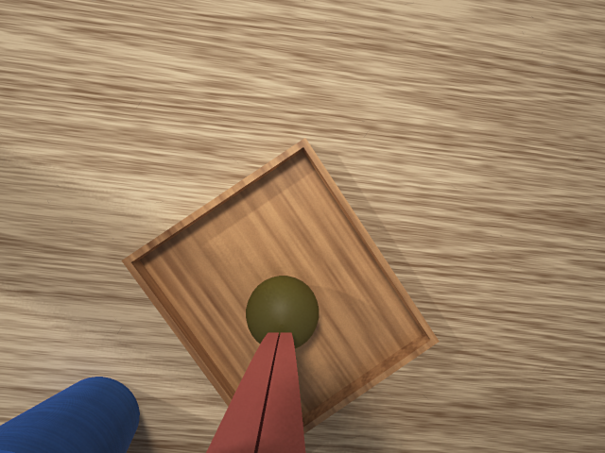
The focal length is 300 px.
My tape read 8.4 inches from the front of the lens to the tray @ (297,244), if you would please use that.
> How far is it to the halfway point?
4.2 inches
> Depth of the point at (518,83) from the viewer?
8.6 inches
